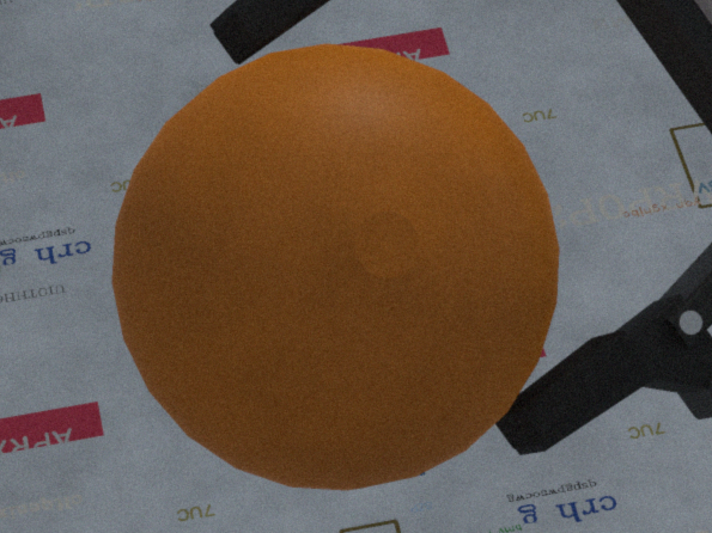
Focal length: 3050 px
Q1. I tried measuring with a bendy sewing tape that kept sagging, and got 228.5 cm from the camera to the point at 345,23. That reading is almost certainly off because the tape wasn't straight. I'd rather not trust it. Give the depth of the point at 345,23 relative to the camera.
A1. Around 189.1 cm.

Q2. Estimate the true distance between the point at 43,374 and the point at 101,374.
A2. Around 3.2 cm.

